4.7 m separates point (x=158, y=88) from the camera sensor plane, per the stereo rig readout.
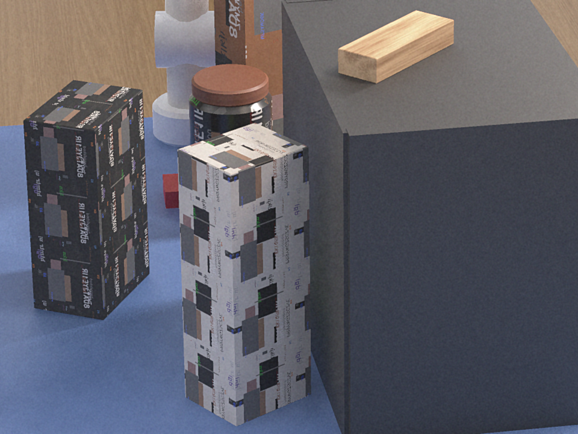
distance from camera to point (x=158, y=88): 4.7 m
